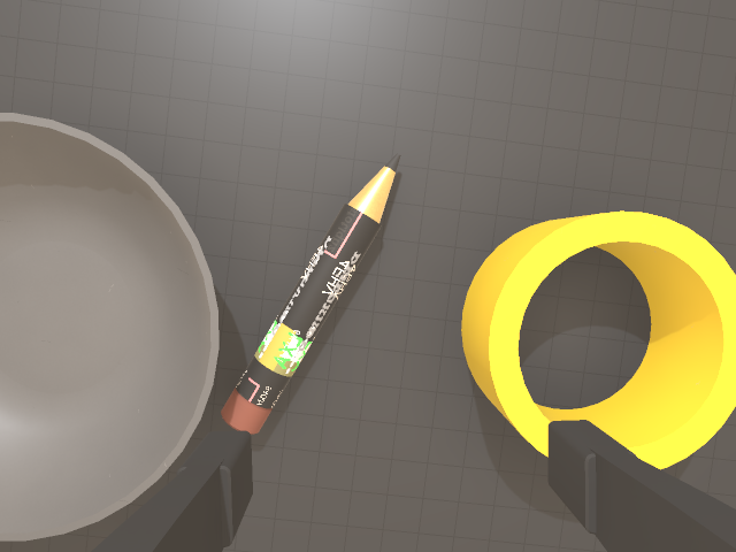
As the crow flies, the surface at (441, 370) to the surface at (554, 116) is 4.9 inches.
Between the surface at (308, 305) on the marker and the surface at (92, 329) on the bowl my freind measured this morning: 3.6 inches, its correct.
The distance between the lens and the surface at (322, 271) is 8.3 inches.
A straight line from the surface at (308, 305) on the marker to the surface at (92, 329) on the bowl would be 3.6 inches long.
